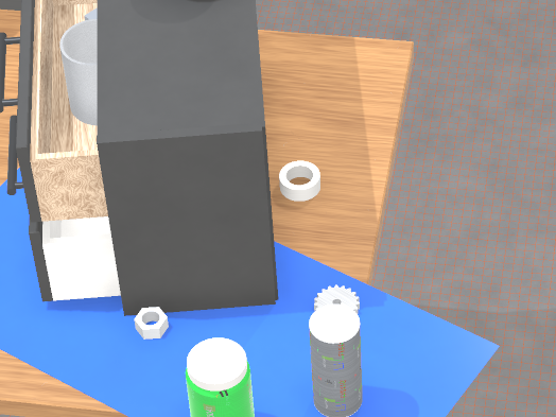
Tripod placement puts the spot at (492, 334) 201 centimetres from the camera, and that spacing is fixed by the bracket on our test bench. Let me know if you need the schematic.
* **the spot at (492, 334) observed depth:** 201 centimetres
